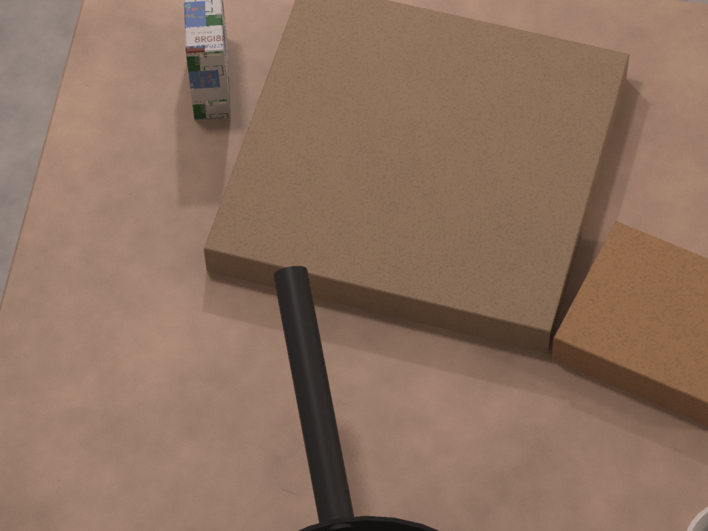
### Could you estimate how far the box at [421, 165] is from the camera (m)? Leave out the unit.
1.79

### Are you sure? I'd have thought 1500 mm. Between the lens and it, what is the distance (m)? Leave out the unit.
1.79

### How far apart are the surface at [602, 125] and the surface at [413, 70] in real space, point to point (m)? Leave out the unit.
0.14

